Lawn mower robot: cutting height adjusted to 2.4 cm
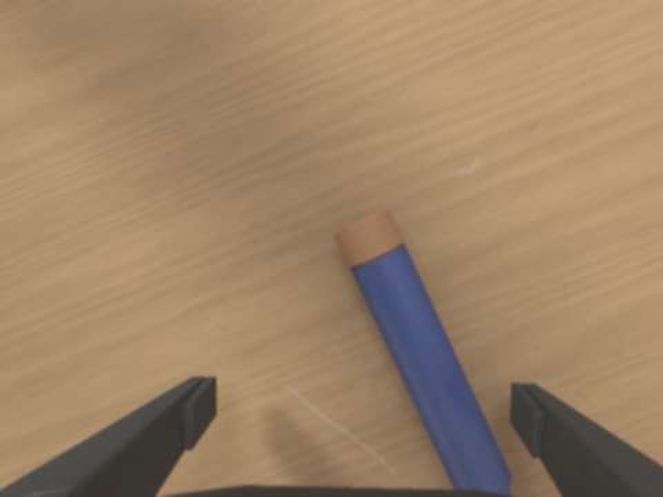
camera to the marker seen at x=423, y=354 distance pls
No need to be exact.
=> 14 cm
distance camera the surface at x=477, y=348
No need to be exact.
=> 16 cm
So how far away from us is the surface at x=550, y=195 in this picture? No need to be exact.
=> 15 cm
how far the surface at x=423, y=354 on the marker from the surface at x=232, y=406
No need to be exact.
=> 6 cm
